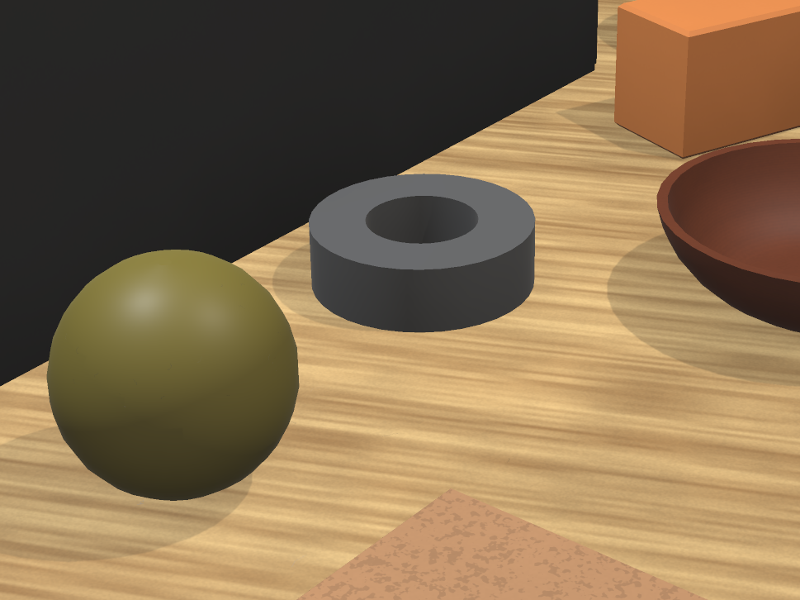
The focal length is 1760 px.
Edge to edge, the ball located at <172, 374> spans 55 mm.
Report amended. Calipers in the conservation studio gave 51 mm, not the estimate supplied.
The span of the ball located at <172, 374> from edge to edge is 51 mm.
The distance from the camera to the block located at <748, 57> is 535 mm.
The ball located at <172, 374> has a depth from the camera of 345 mm.
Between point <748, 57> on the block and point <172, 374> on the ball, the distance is 253 mm.
